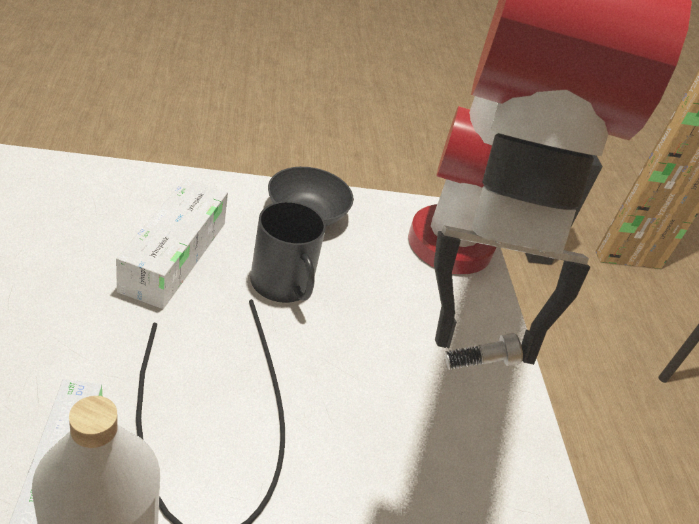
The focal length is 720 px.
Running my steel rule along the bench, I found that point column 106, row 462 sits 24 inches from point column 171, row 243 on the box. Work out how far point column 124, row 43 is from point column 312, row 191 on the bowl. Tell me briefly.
Straight line: 99.1 inches.
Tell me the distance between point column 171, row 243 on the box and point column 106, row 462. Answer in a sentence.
I get 24 inches.
